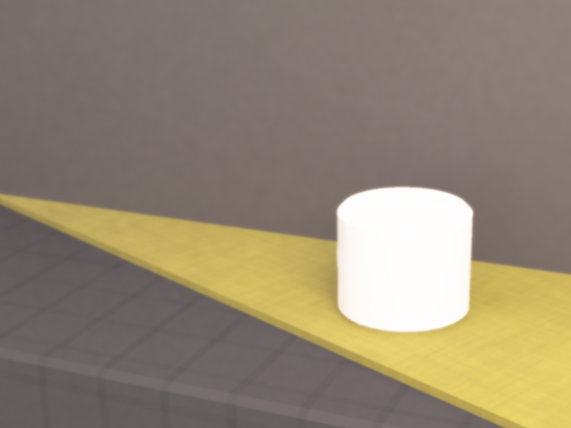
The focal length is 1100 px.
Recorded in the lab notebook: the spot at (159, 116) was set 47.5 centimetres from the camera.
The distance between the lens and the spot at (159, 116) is 47.5 centimetres.
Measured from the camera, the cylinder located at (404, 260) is 35.8 centimetres away.
